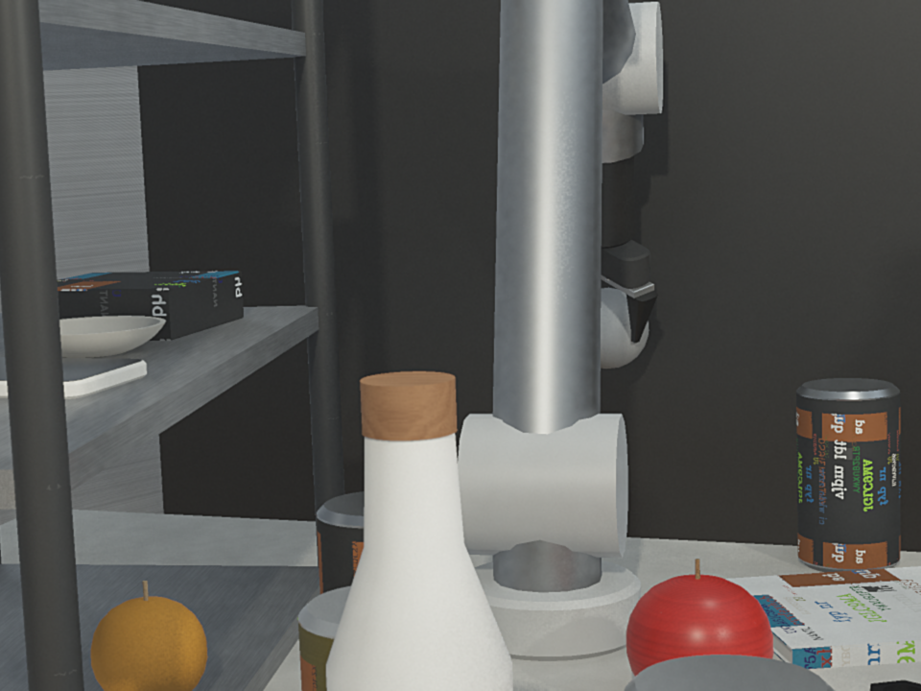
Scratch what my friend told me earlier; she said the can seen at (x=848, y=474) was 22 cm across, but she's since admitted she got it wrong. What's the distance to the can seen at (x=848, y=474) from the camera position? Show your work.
True size ≈ 6.4 cm
Endpoints: (798, 475), (899, 474)
Apparent size = sqrt((899 - 798)^2 + (475 - 474)^2) = 101 px
Focal length ≈ 1710 px
Depth = focal length * true size / apparent size = 1710 * 6.4 / 101 = 108.4 cm
